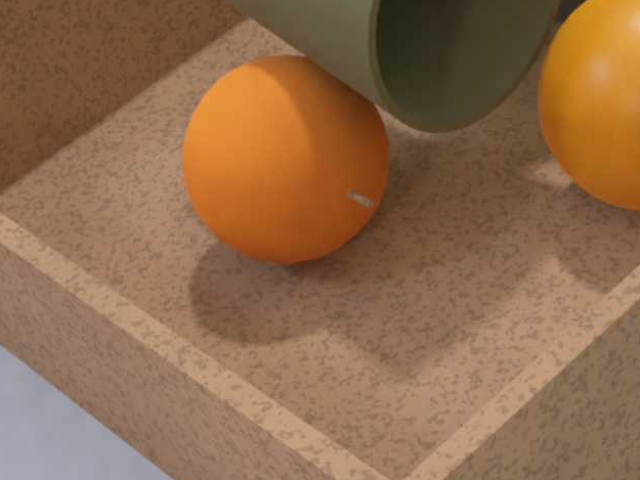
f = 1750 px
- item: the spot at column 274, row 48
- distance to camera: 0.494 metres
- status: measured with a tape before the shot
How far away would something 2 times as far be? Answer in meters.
0.988 metres
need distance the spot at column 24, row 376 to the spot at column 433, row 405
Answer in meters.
0.105 metres
